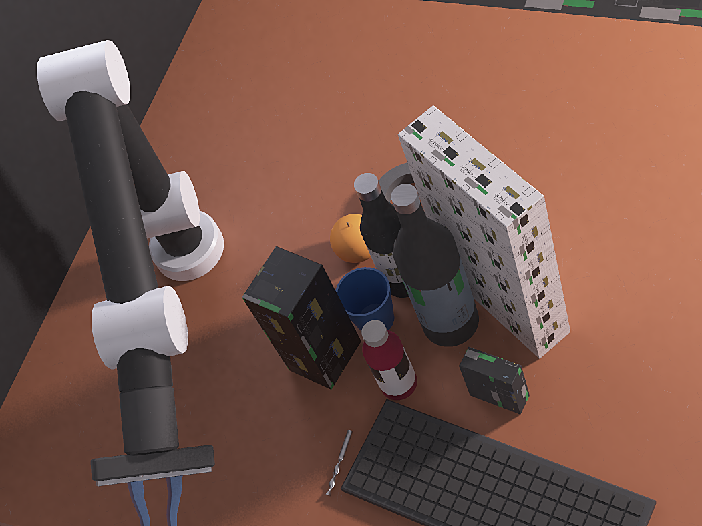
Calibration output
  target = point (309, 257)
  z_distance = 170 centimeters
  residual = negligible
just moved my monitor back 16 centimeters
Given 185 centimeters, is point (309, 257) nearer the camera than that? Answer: Yes.
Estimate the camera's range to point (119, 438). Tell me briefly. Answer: 162 centimeters from the camera.
